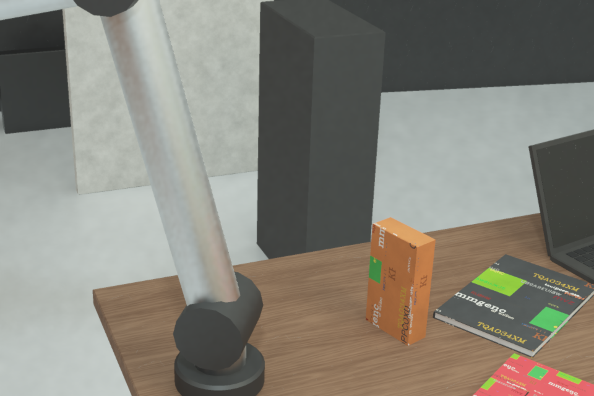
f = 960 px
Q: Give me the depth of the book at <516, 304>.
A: 1.49 metres
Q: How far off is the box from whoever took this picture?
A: 1.37 metres
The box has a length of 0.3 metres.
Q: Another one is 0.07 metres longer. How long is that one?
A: 0.37 metres
